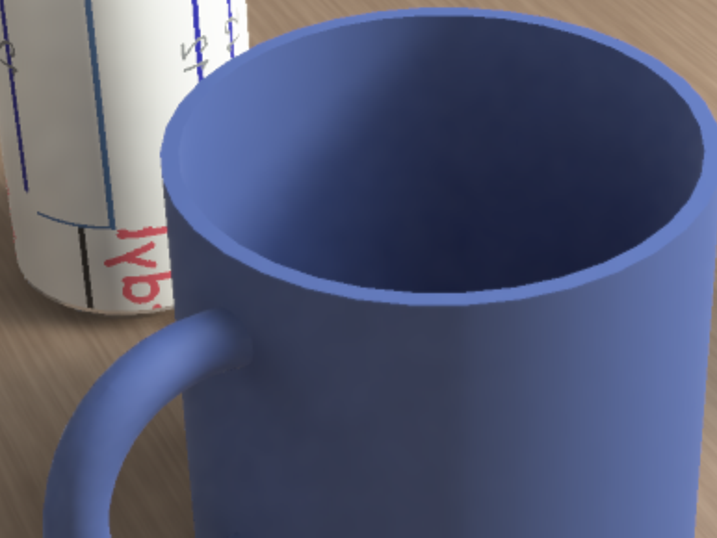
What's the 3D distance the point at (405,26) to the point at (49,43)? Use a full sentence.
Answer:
In the real scene, the point at (405,26) and the point at (49,43) are separated by 0.072 meters, point to point.
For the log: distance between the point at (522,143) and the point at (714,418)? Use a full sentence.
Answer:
The vector from the point at (522,143) to the point at (714,418) has a length of 0.069 meters.
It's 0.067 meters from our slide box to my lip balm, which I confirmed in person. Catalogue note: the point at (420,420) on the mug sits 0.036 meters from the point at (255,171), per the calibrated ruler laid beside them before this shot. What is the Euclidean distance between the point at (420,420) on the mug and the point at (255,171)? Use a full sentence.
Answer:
From the point at (420,420) on the mug to the point at (255,171) it is 0.036 meters.
